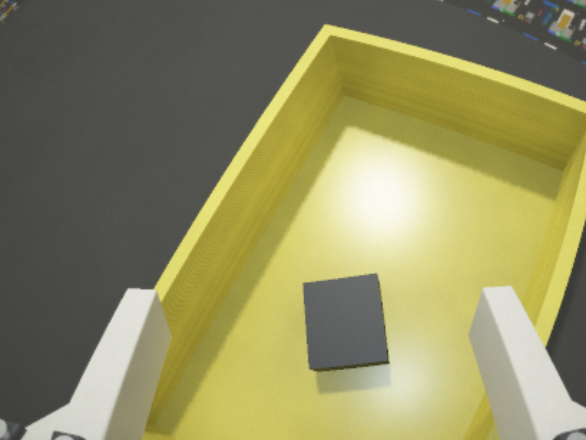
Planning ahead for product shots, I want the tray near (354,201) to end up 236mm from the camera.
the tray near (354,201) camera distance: 201mm
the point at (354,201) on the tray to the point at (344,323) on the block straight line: 61mm
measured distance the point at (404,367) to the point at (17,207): 255mm
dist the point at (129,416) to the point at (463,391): 129mm
